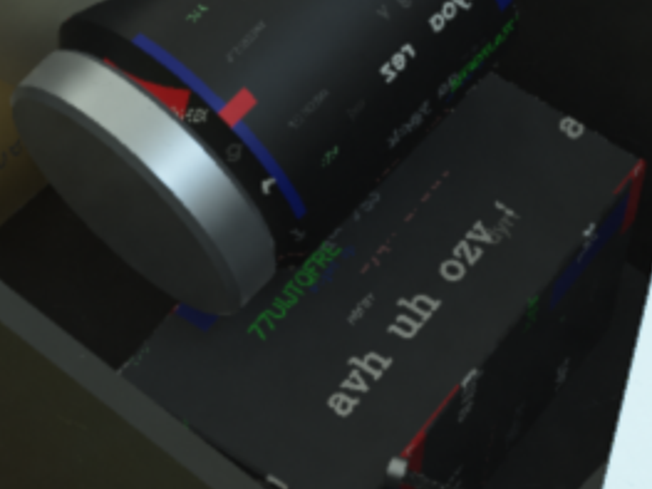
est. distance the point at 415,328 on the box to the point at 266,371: 36 mm
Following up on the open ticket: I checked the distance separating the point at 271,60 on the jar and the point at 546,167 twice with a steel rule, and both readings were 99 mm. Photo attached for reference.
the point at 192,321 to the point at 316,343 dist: 28 mm
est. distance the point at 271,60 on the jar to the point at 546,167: 99 mm
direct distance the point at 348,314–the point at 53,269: 116 mm
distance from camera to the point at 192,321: 774 mm
